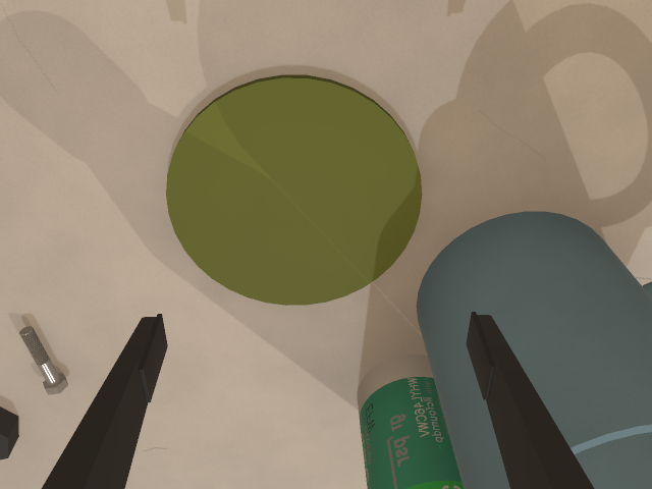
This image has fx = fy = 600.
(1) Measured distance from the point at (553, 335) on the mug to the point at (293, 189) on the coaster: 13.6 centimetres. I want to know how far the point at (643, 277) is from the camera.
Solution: 33.9 centimetres
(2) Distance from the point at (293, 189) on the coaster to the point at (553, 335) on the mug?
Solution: 13.6 centimetres
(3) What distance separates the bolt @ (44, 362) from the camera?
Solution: 34.1 centimetres
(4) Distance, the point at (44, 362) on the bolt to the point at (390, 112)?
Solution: 23.8 centimetres
